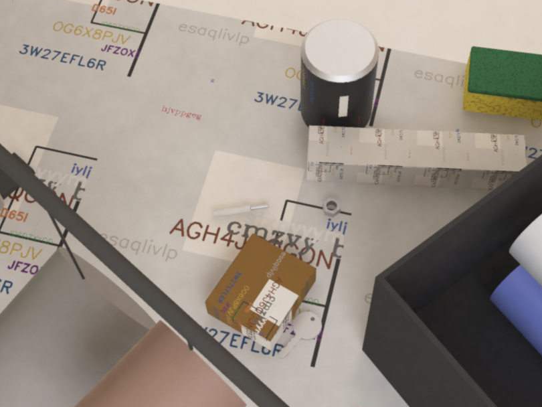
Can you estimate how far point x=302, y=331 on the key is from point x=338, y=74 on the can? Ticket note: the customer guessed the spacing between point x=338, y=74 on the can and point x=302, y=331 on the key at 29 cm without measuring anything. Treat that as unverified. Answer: 23.8 cm.
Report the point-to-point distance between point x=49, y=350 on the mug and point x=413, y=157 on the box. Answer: 43 cm.
